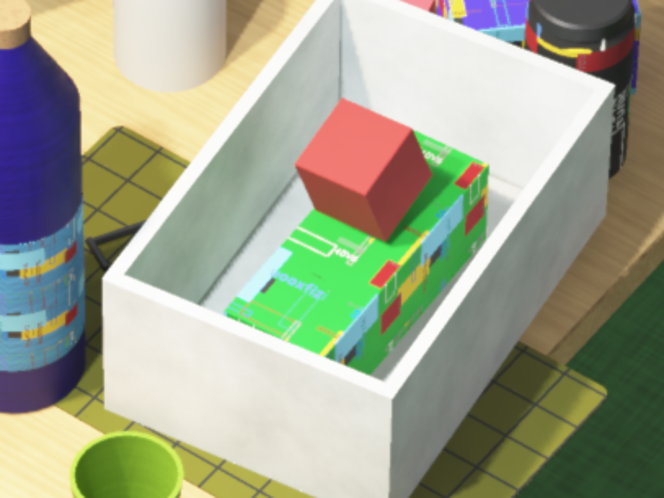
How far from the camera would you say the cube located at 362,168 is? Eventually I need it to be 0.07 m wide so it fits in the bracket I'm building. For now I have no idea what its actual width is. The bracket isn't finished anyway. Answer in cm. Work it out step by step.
True size ~ 7.5 cm
Endpoints: (315, 134), (412, 203)
Apparent size = sqrt((412 - 315)**2 + (203 - 134)**2) = 119 px
Focal length ~ 6420 px
Depth = focal length * true size / apparent size = 6420 * 7.5 / 119 = 404.6 cm
